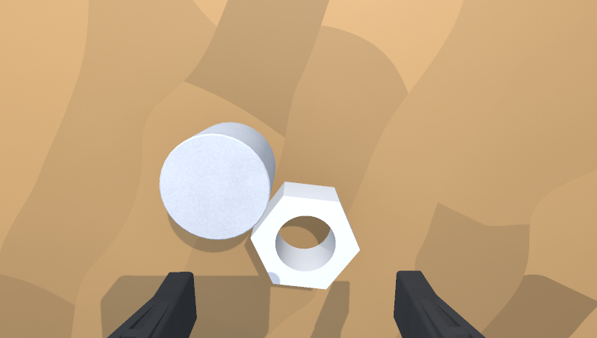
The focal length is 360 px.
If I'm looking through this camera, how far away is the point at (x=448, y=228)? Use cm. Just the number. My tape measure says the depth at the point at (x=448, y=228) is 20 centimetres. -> 20
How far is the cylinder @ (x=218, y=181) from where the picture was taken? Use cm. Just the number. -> 14.9
